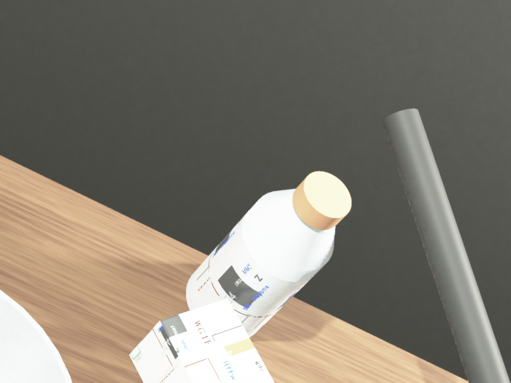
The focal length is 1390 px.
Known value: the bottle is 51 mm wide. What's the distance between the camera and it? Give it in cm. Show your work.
Real span ≈ 5.1 cm (as stated)
Endpoints: (240, 220), (304, 284)
Span in pixels = sqrt((304 - 240)^2 + (284 - 220)^2) = 91 px
Distance = focal length * real span / span in pixels = 1390 * 5.1 / 91 = 77.9 cm
